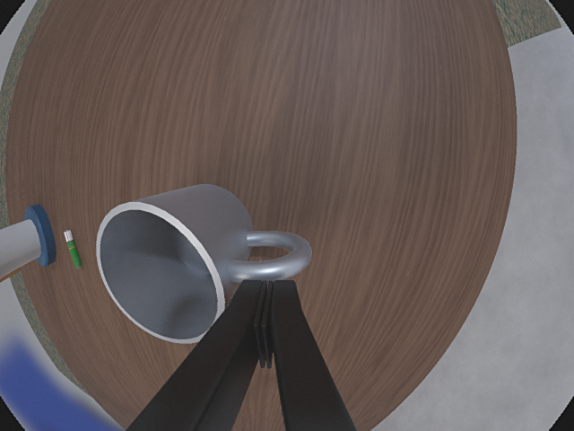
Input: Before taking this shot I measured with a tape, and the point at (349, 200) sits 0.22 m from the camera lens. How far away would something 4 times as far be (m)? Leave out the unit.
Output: 0.88
